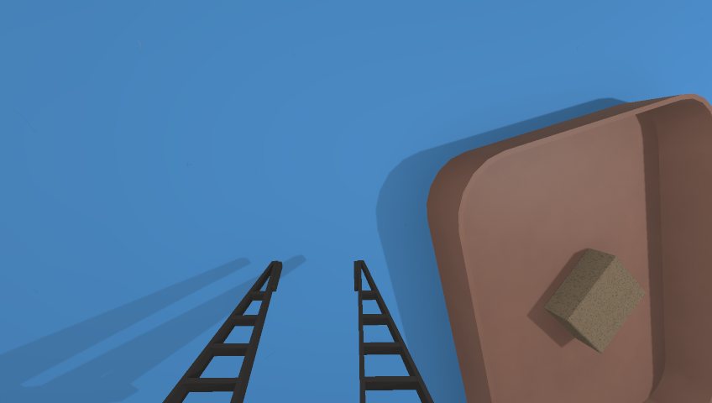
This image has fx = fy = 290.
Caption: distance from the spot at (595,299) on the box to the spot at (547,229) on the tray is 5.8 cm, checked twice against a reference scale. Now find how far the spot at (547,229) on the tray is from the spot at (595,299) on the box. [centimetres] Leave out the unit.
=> 5.8
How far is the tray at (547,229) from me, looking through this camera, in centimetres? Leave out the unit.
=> 21.1
